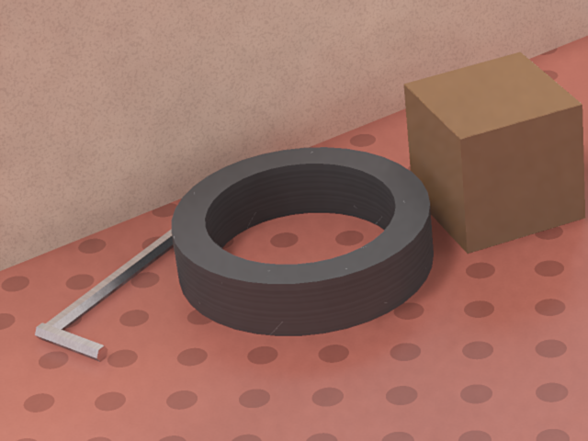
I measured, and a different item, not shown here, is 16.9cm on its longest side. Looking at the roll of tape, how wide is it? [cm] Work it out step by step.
Depth ≈ 77.8 cm
Endpoints: (175, 254), (431, 229)
Span in pixels = √((431 - 175)² + (254 - 229)²) = 257 px
Focal length ≈ 1990 px
Physical span = depth × span in pixels / focal length = 77.8 × 257 / 1990 = 10.0 cm
